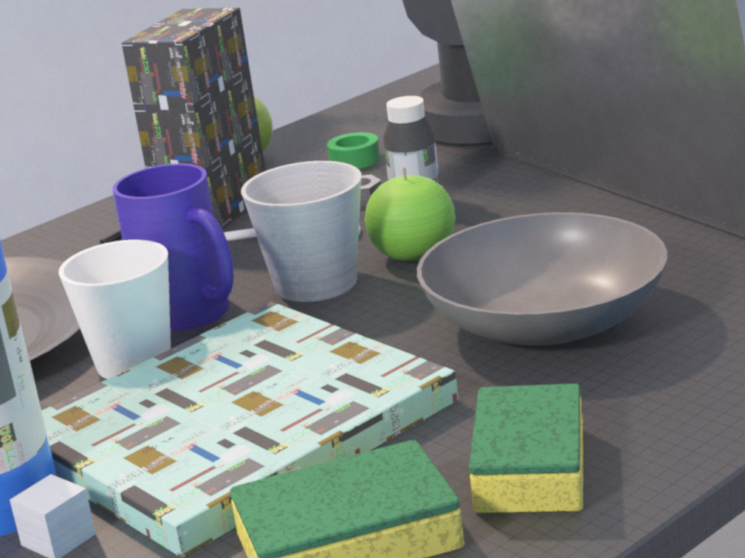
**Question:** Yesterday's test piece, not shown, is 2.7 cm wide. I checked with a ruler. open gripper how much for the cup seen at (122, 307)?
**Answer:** Approx. 7 cm.

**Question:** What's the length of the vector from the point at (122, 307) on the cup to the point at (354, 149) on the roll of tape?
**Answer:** Approx. 42 cm.

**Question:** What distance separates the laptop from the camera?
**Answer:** Approx. 113 cm.

